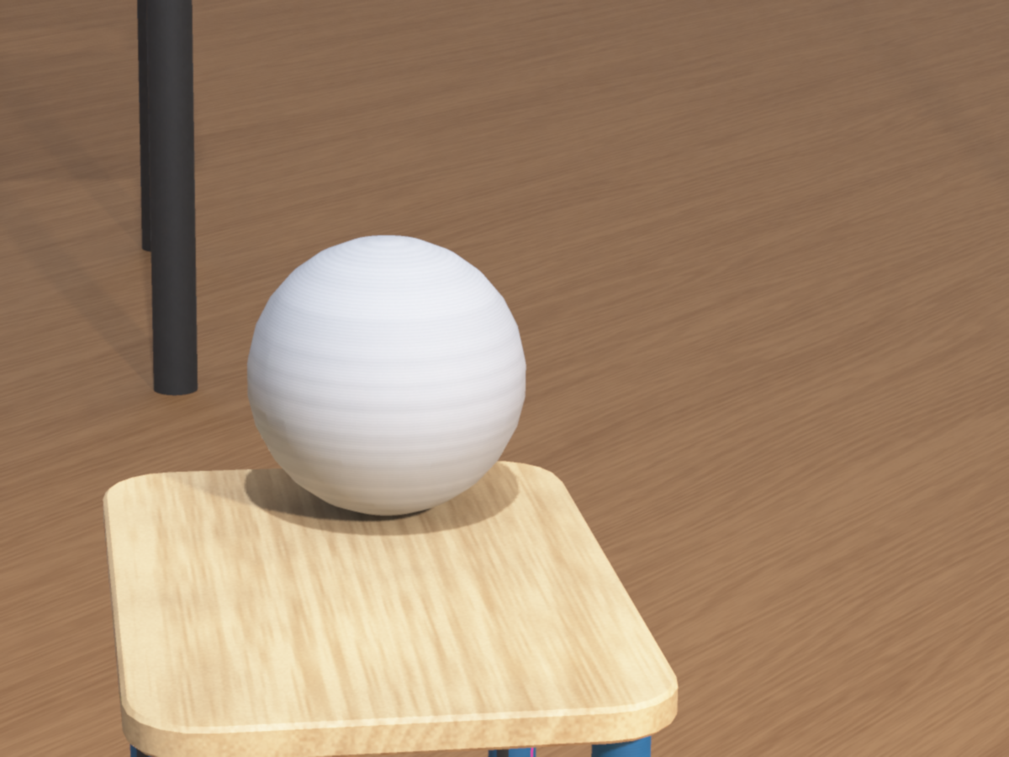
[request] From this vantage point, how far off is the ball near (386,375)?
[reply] 0.642m
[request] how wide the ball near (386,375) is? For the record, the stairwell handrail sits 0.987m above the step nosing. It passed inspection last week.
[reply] 0.065m
